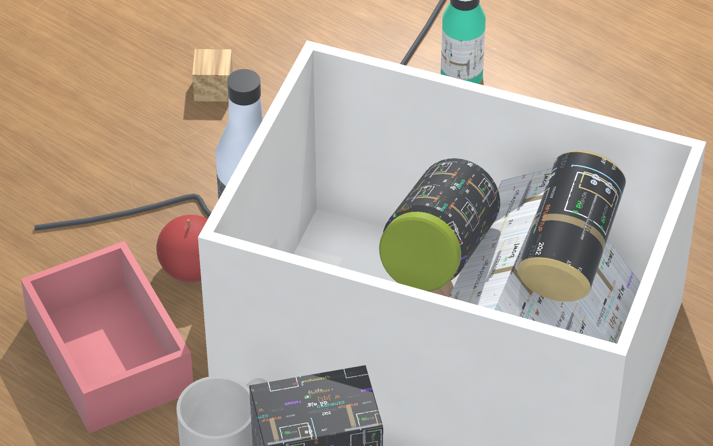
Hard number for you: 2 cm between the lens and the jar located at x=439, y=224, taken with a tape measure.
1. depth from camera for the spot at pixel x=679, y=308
2.27 meters
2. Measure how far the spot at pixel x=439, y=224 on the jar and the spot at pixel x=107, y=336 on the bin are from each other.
0.39 meters
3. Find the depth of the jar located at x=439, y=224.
It looks closer to 2.03 meters, so I'd double-check that 2 cm.
